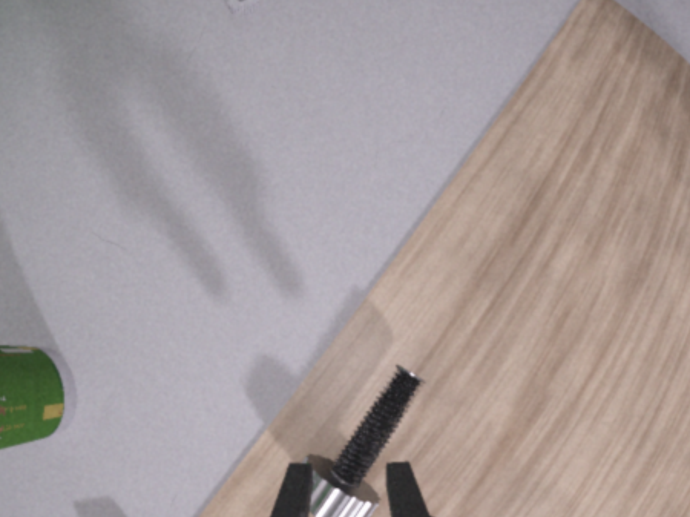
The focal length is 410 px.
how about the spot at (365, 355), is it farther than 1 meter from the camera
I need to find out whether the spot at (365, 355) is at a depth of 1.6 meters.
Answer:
No
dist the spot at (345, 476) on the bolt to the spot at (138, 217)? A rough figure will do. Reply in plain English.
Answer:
Just about 0.21 meters.
